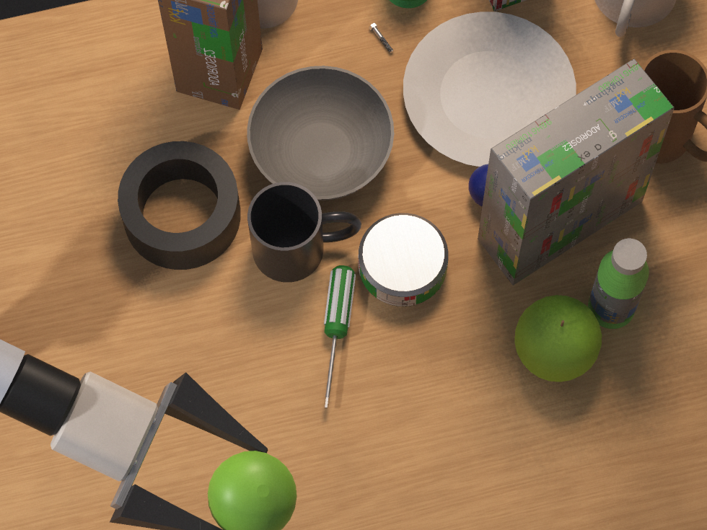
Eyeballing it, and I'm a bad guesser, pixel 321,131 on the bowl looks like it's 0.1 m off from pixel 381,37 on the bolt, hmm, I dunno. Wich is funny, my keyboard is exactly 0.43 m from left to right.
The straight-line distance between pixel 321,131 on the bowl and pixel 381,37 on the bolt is 0.12 m.
